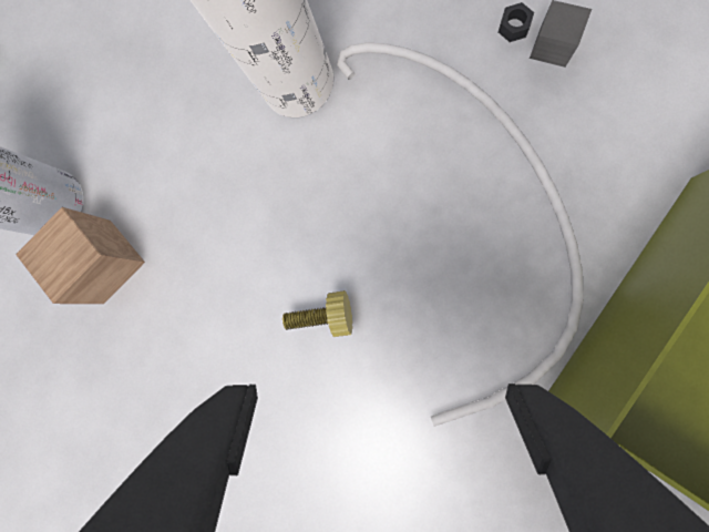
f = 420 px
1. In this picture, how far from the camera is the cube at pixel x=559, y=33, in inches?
10.1
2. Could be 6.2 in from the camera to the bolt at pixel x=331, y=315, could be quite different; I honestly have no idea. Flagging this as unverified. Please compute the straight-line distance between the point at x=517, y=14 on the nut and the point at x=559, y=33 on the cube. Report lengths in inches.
1.6
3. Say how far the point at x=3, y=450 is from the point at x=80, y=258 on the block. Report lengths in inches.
6.8
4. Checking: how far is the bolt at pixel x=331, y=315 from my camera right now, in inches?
10.1
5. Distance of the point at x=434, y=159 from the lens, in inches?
11.2
